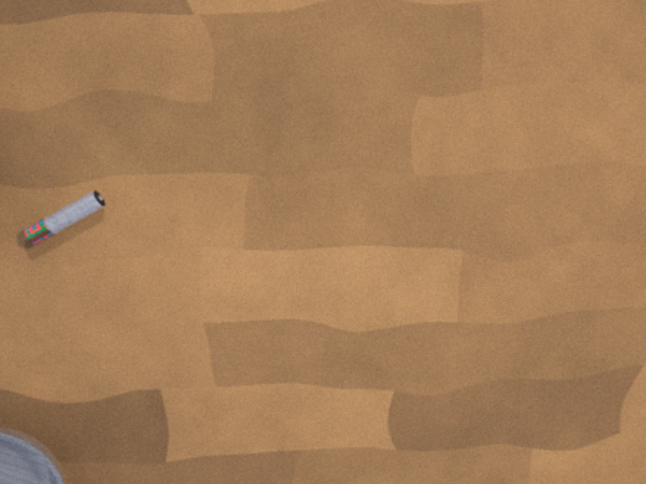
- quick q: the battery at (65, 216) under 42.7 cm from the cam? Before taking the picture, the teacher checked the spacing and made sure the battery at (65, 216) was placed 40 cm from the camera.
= Yep.
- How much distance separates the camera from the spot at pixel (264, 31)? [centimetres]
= 39.1
